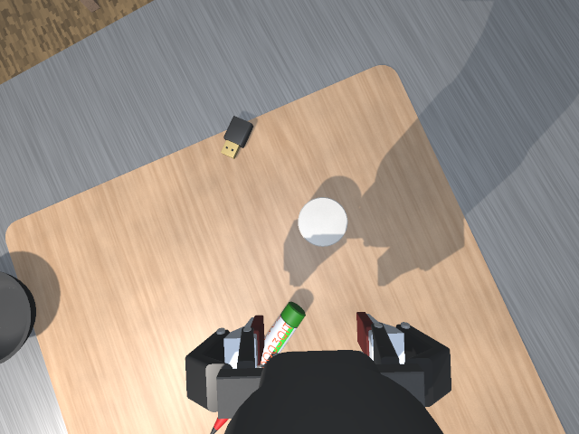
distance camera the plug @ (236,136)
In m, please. 0.187
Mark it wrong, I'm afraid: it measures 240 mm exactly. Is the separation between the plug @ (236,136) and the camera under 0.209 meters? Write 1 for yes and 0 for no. 0
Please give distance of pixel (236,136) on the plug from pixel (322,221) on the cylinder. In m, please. 0.13
